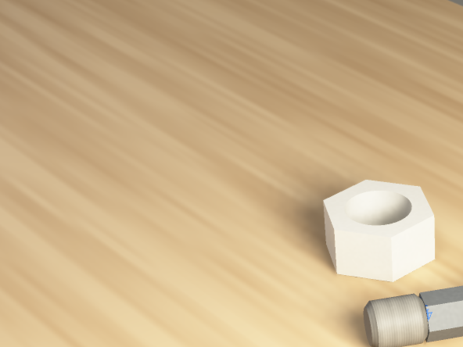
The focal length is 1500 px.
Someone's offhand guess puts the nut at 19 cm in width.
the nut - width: 2 cm
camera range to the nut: 28 cm
